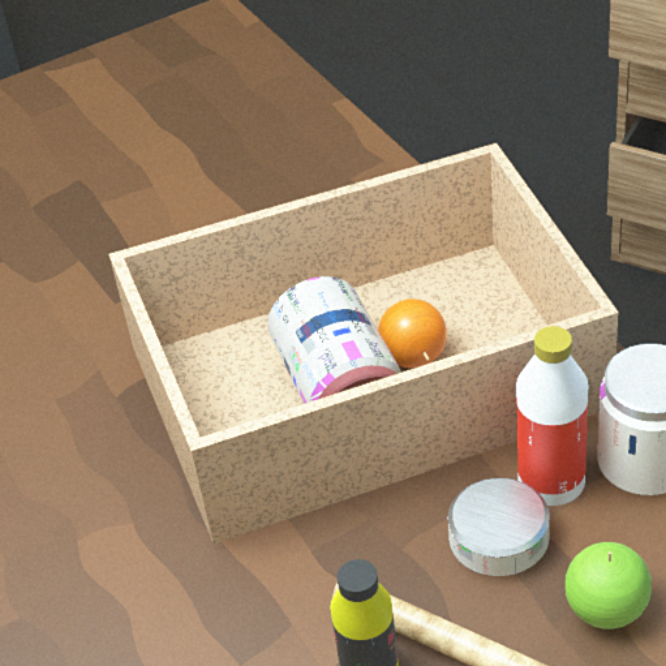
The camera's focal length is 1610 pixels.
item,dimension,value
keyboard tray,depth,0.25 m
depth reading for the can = 1.3 m
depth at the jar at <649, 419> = 1.3 m
